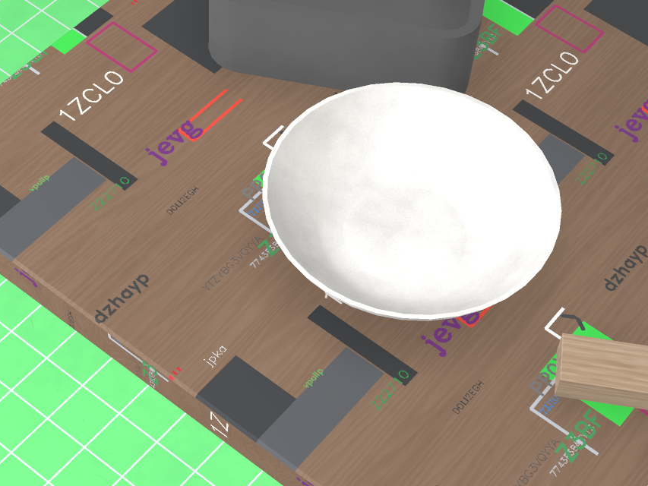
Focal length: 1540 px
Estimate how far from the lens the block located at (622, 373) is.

0.902 m

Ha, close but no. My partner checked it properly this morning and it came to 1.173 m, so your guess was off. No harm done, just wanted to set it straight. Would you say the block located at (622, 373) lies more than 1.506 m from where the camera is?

no

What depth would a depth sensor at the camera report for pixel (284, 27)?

1.31 m

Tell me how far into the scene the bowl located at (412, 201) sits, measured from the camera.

1.284 m

